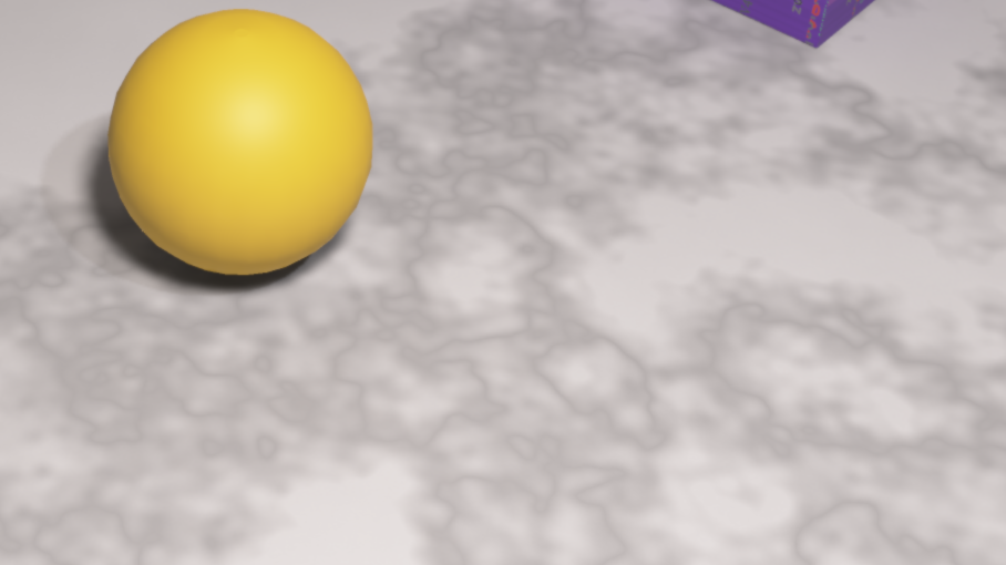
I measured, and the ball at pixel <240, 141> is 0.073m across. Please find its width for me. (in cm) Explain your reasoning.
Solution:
True span = 7.3 cm (your figure)
So the width is 7.3 cm.
